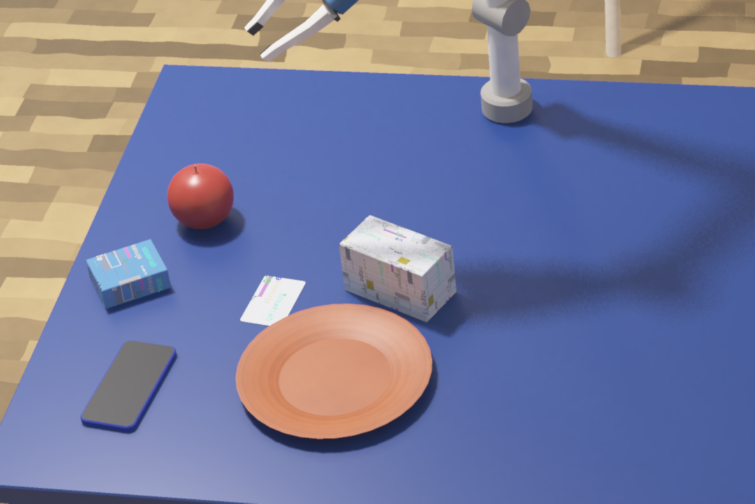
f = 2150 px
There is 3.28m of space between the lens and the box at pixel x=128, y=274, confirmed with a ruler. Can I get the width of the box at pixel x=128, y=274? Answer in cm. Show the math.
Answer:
Distance from the camera = 328.0 cm, as given
Endpoints: (94, 285), (163, 262)
Span in the image = √((163 − 94)² + (285 − 262)²) = 73 px
Actual span = distance from the camera × span in the image ÷ focal length = 328.0 × 73 ÷ 2150 = 11.1 cm
